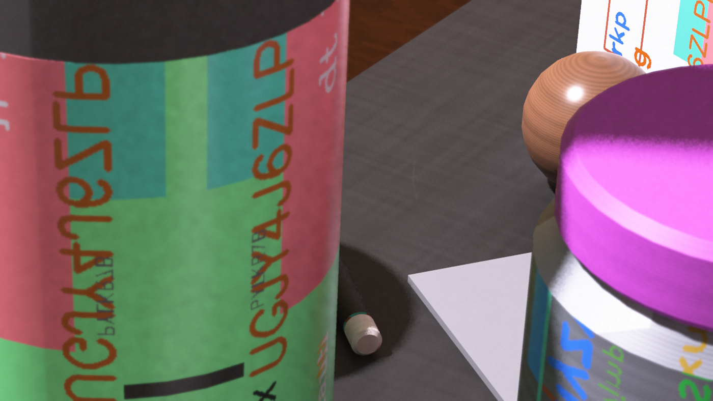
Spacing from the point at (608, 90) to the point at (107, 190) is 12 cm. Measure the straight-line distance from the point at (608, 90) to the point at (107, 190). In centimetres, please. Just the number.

12

